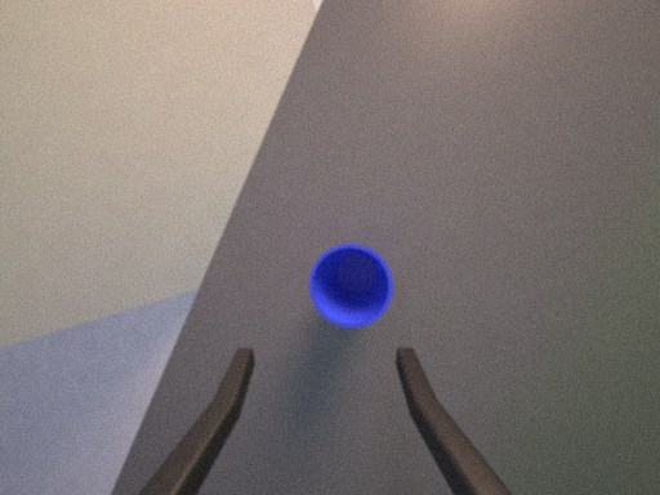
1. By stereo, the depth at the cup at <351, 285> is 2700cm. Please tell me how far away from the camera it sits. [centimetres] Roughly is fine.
It looks closer to 31cm, so I'd double-check that 2700cm.
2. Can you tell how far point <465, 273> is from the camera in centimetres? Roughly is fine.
30cm.
